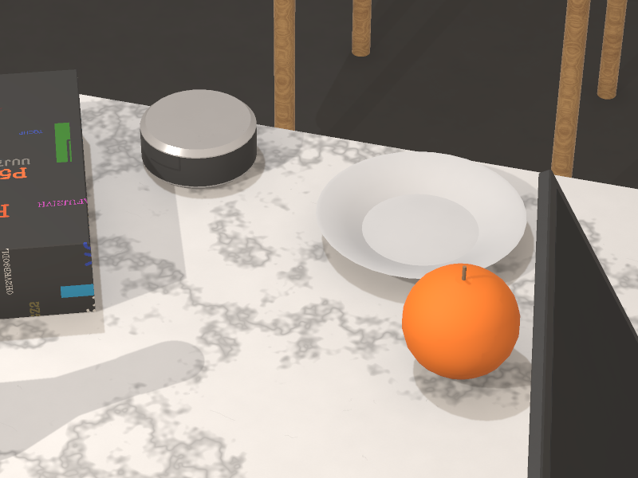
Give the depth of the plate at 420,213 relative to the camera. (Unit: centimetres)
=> 143.1 centimetres
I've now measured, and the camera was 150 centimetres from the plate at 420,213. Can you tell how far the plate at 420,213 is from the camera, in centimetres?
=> 150 centimetres
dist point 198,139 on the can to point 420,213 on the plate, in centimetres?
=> 17.6 centimetres
